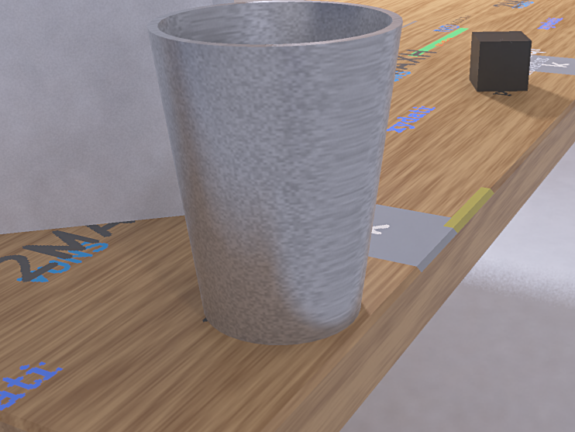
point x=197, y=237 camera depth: 27 centimeters
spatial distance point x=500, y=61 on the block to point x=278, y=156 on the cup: 34 centimeters
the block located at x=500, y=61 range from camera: 55 centimeters
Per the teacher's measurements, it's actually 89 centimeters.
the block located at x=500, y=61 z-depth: 89 centimeters
